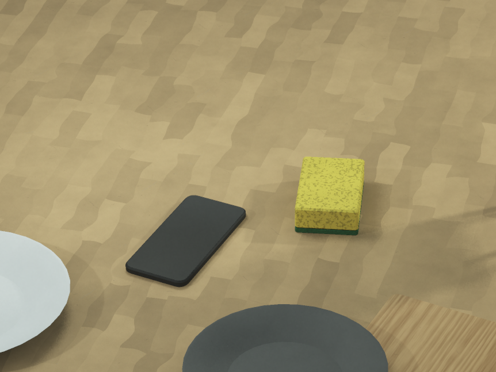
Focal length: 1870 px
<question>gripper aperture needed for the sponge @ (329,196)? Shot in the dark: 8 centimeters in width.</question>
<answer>Approximately 7 centimeters.</answer>
